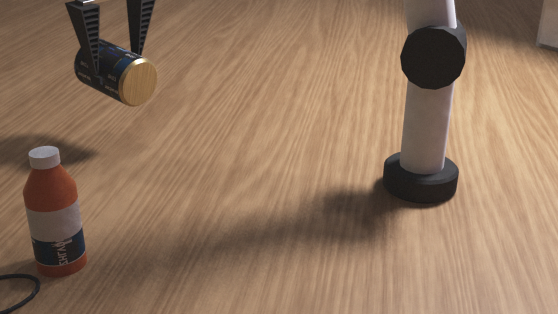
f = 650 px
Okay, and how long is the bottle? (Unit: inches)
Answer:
5.8
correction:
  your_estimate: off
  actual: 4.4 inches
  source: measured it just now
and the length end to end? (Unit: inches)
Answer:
4.4
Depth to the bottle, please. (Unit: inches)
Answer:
20.4
